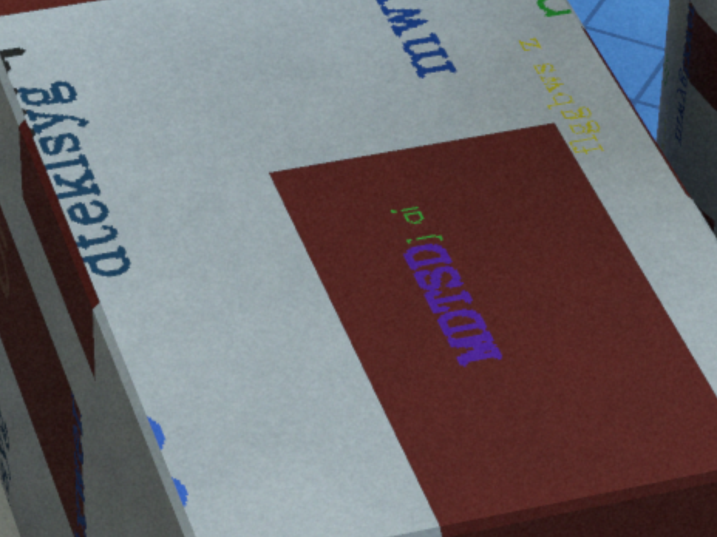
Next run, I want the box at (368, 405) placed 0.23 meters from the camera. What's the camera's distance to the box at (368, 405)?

Maybe 0.347 meters.

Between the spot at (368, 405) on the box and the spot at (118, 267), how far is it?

Around 0.033 meters, point to point.

